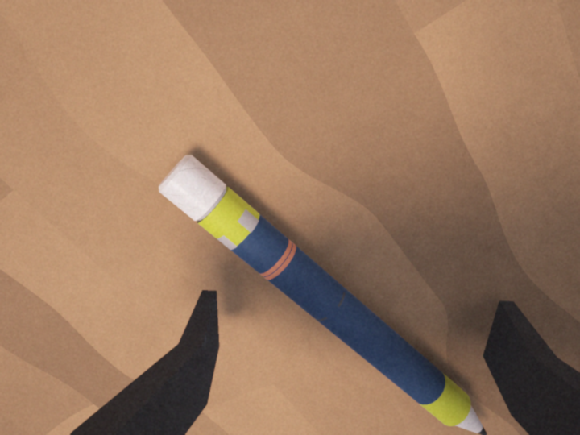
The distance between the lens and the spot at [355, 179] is 12.9 cm.
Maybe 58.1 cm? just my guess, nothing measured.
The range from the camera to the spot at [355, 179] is 12.9 cm.
